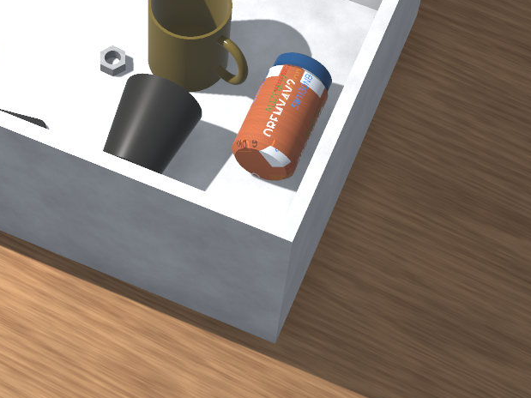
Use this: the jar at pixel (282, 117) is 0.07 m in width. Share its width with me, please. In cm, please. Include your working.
Actual span = 7.0 cm (given)
So the width is 7.0 cm.
